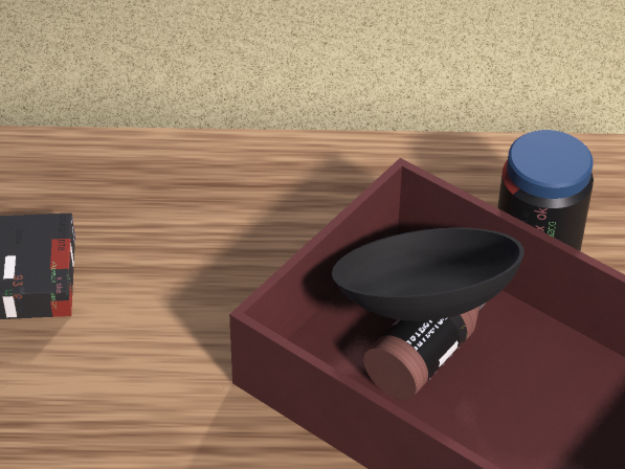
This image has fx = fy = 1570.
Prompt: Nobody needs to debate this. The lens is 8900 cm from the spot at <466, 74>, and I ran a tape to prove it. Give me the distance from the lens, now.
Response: 8900 cm can't be right. It looks like about 239.8 cm.

